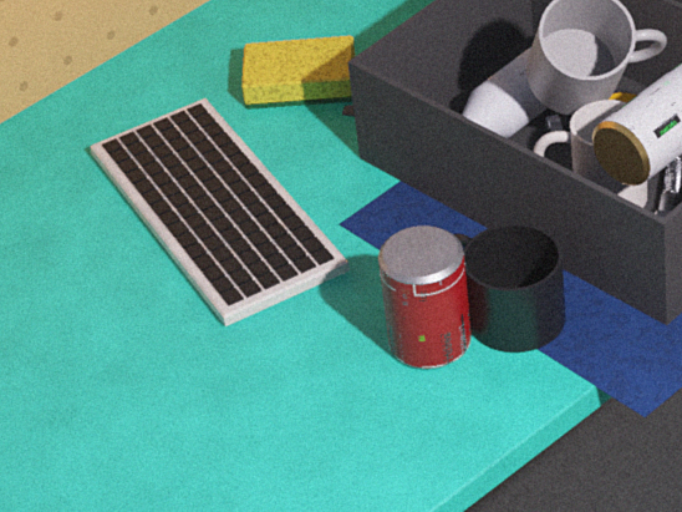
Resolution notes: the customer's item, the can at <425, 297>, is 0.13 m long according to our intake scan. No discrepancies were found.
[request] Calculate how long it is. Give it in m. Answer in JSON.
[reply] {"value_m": 0.13}
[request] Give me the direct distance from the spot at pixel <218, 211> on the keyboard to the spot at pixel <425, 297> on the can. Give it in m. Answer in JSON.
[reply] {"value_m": 0.32}
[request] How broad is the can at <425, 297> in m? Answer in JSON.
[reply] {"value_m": 0.08}
